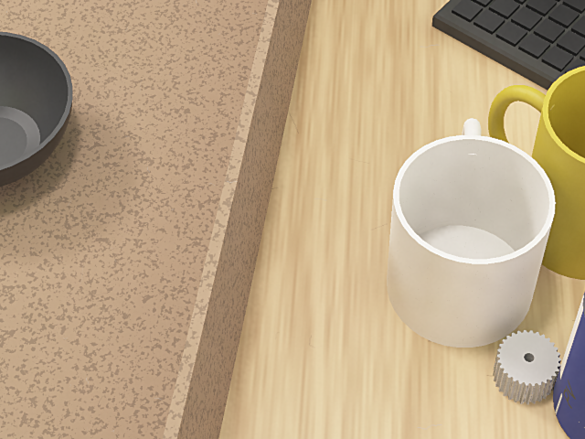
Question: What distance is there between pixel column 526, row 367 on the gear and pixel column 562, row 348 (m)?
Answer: Approximately 0.043 m

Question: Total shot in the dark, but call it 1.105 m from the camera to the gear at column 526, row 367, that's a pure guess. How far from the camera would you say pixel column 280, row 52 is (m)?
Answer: Approximately 0.769 m

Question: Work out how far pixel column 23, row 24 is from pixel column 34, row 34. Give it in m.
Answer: Approximately 0.014 m

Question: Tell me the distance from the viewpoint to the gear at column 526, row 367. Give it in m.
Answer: Approximately 0.698 m

